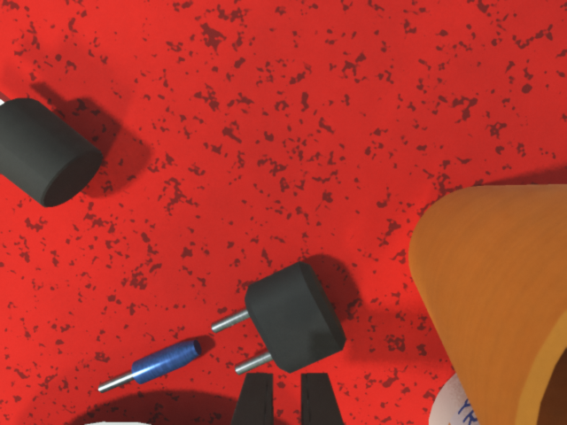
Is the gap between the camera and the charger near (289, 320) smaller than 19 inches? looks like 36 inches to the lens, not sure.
yes
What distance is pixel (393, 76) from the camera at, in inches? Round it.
about 6 inches
